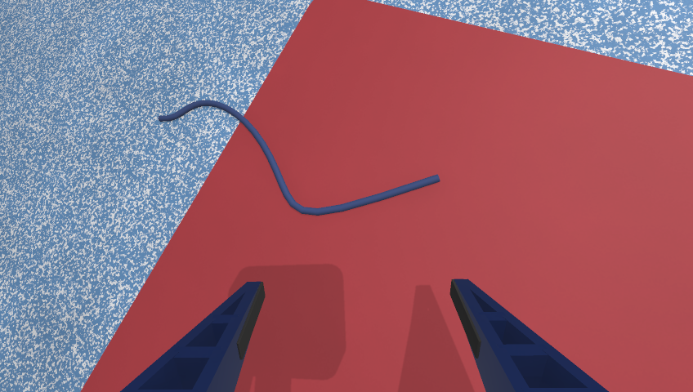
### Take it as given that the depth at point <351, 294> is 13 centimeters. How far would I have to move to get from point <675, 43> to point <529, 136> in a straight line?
around 6 centimeters

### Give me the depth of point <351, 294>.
13 centimeters

